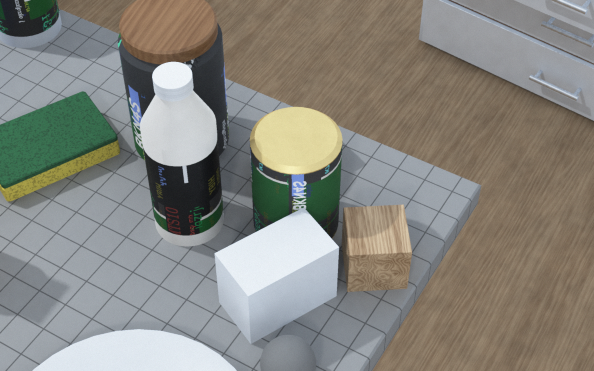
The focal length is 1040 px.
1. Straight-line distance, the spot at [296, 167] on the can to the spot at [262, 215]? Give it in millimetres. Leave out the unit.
75
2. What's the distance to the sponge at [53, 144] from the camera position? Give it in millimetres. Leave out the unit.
935
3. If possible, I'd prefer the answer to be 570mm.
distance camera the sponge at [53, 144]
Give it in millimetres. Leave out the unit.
935
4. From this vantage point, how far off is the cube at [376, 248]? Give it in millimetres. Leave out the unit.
826
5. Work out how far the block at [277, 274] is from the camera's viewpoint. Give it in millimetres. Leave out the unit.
789
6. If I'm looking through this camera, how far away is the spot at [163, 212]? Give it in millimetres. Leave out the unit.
865
